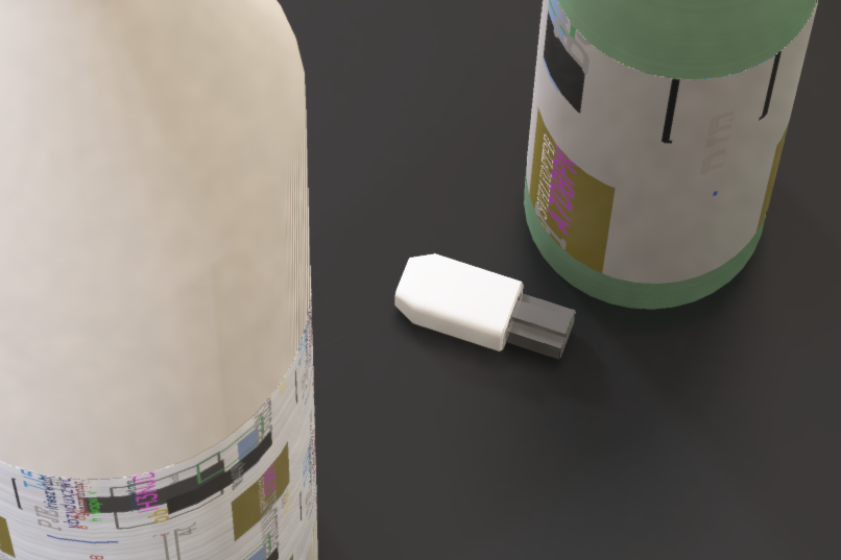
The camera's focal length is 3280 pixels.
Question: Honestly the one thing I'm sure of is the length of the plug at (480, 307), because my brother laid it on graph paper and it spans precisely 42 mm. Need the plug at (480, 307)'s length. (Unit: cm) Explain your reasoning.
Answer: Actual size ~ 4.2 cm (as stated)
No estimate is needed, so the answer is 4.2 cm.
